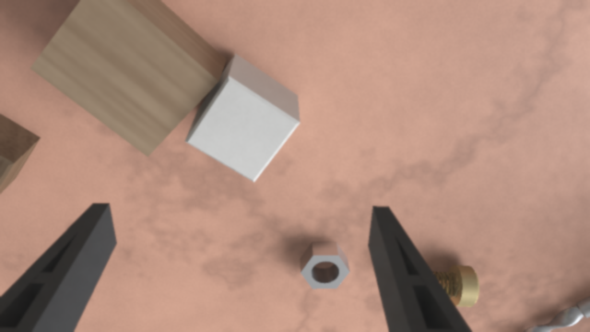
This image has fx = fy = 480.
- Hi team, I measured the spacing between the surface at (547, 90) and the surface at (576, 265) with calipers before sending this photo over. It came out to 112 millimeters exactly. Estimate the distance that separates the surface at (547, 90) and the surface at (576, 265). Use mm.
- 112 millimeters, going by the figure you gave.
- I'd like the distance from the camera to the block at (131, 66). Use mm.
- 182 millimeters from the camera.
